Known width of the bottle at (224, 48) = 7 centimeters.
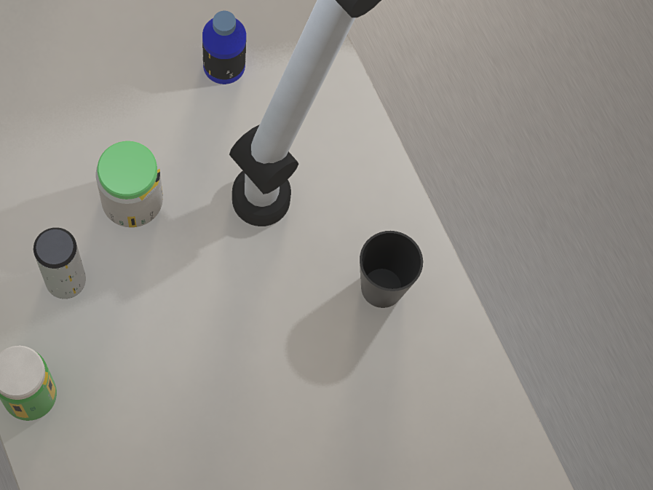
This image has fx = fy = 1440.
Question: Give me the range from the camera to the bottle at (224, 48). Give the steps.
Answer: Actual size = 7.0 cm (given)
Opposite edges: (202, 47), (245, 47)
Size in pixels = 245 - 202 = 43 px
Distance from the camera = focal length · actual size / size in pixels = 1440 · 7.0 / 43 = 234.4 cm
